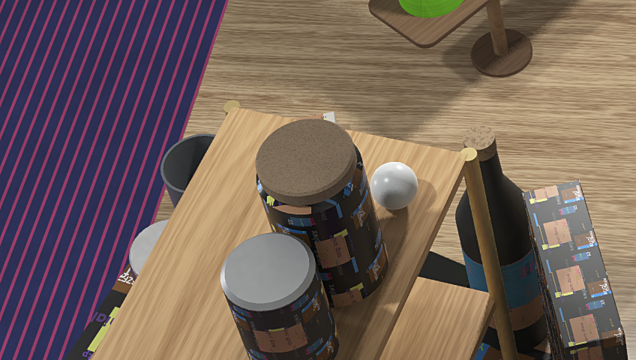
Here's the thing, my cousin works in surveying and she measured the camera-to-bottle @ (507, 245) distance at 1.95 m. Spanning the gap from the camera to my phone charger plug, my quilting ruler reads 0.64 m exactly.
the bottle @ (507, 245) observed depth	1.95 m
